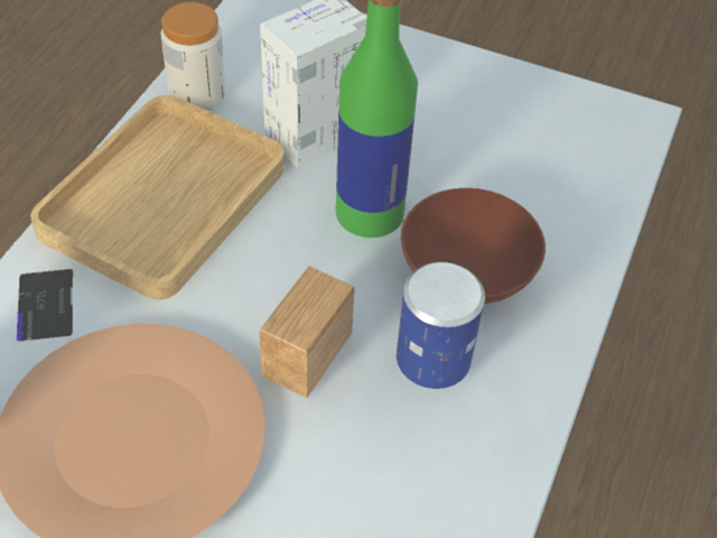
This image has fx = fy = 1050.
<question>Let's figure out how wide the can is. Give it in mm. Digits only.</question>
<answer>71</answer>
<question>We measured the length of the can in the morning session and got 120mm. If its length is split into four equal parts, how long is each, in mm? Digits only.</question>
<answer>30</answer>
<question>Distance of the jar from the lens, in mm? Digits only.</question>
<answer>1138</answer>
